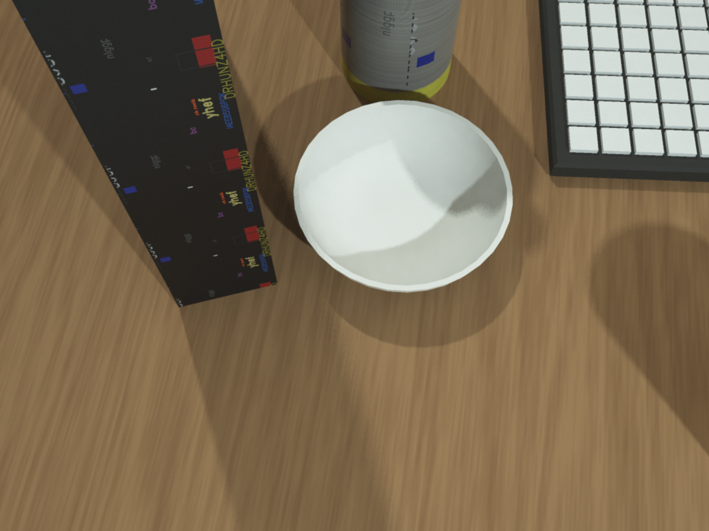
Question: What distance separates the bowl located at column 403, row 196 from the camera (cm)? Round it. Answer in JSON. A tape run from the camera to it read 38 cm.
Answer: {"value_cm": 38}

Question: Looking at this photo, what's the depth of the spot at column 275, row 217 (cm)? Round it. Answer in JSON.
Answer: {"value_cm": 38}

